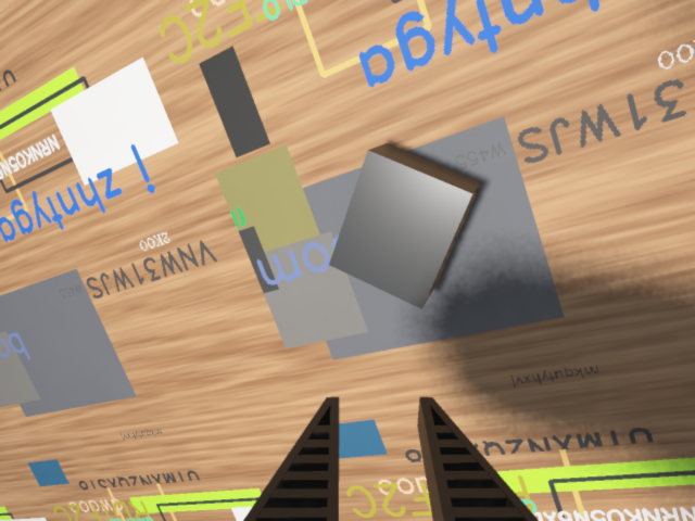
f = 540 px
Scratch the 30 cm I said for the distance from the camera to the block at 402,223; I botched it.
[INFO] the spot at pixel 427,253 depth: 20.7 cm
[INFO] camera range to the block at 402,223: 20.7 cm
